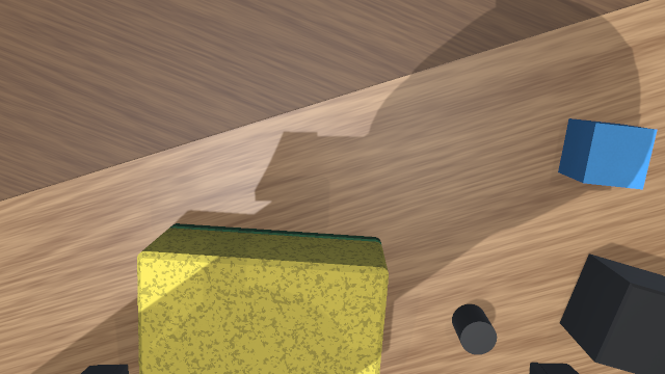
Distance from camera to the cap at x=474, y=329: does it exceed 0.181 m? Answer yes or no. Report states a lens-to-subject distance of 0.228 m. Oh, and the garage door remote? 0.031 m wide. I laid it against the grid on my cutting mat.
yes

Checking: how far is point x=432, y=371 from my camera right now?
about 0.254 m

